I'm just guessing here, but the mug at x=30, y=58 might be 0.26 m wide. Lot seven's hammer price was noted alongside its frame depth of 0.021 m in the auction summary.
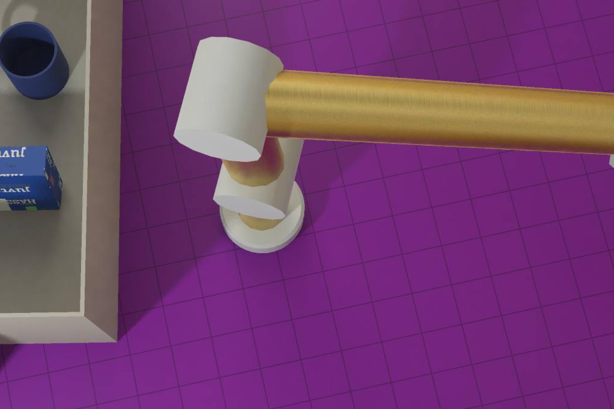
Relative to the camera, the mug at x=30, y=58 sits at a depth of 1.37 m.
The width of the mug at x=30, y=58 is 0.1 m.
